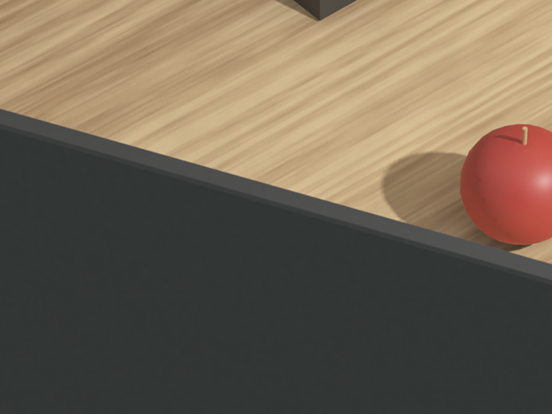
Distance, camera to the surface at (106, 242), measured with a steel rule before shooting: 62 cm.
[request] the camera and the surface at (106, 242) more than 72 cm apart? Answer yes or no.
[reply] no
